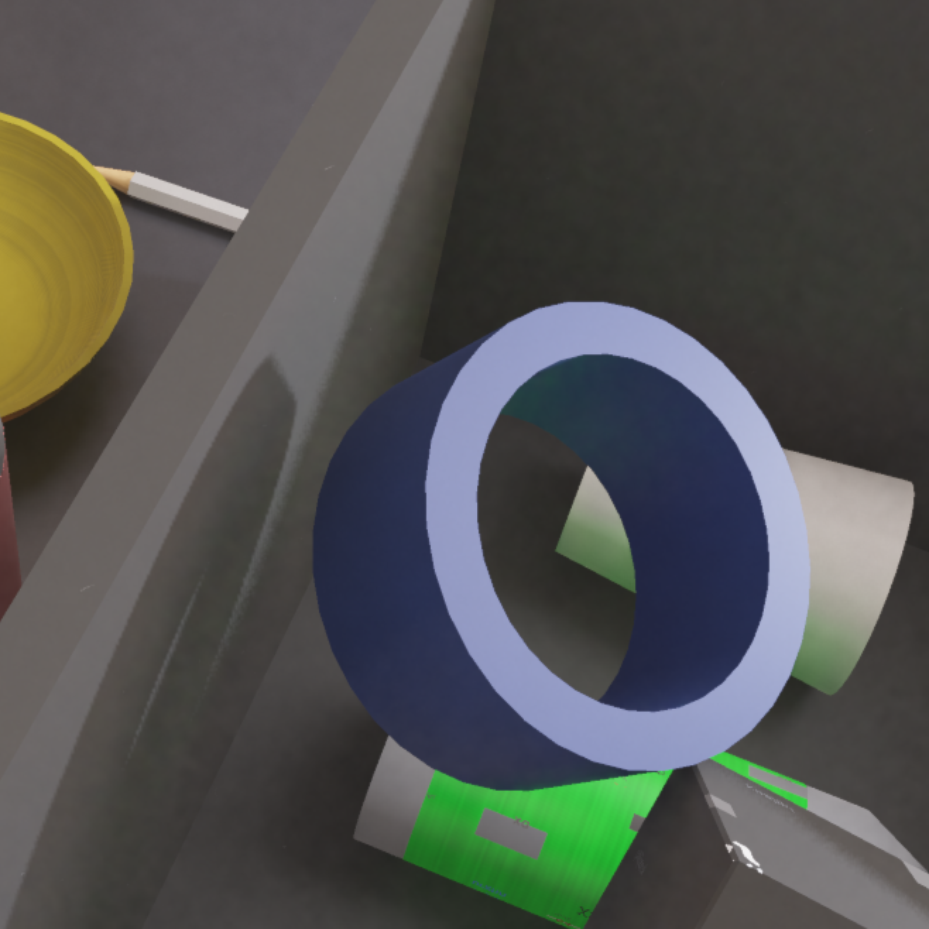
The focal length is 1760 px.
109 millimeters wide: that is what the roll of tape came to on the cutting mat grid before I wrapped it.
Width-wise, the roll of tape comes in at 109 millimeters.
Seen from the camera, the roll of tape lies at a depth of 410 millimeters.
